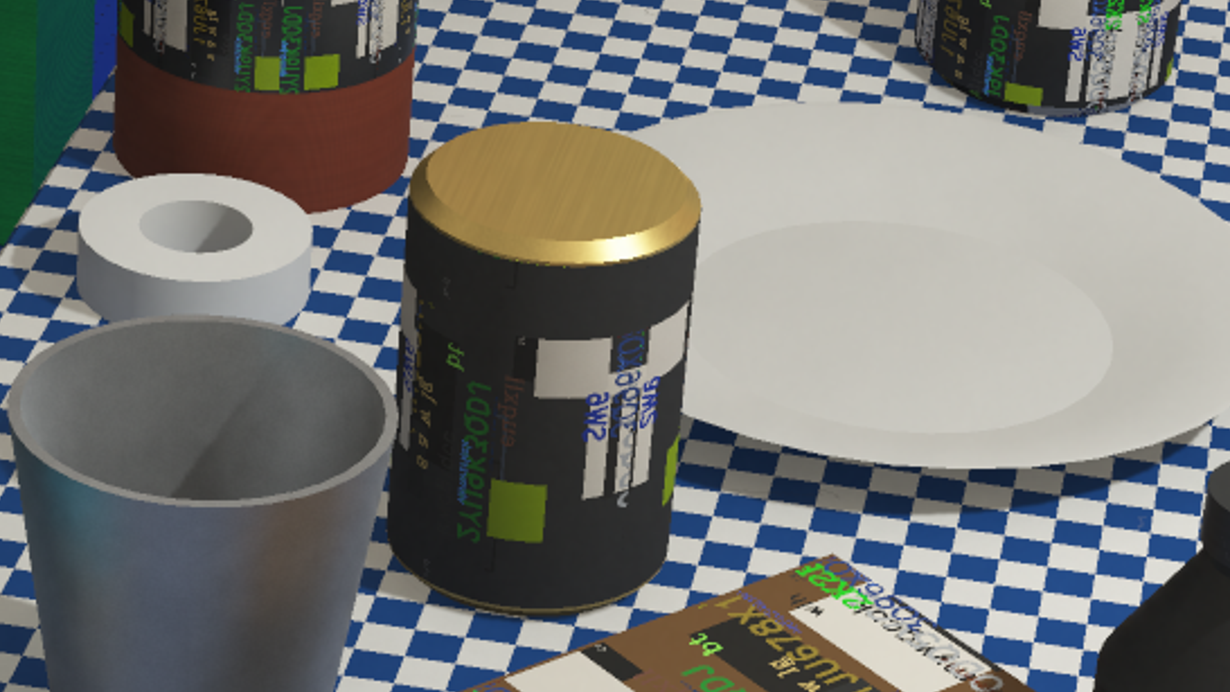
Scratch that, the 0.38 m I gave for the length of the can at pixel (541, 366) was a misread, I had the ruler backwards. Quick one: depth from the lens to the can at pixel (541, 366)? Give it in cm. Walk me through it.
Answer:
Physical size ≈ 12.8 cm
Edges: (526, 616), (559, 121)
Size in the image = √((559 − 526)² + (616 − 121)²) = 496 px
Focal length ≈ 4950 px
Distance = focal length × physical size ÷ size in the image = 4950 × 12.8 ÷ 496 = 127.7 cm
